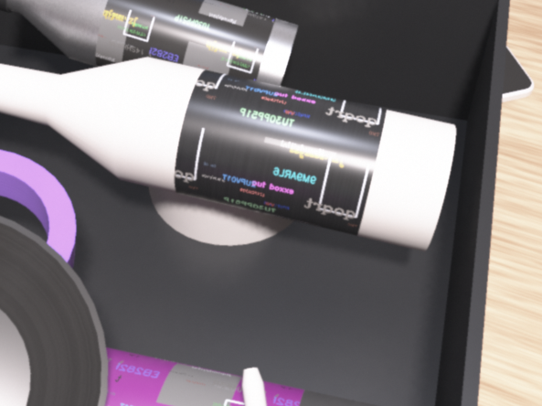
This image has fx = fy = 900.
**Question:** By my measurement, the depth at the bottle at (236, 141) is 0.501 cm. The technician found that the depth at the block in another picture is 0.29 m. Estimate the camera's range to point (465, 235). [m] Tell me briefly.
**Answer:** I'd say 0.524 m.

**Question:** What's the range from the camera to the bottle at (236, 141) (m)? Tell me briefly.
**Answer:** That 0.501 cm doesn't fit this picture. I'd estimate 0.501 m.

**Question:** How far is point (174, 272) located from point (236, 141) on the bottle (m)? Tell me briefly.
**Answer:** My estimate is 0.123 m.

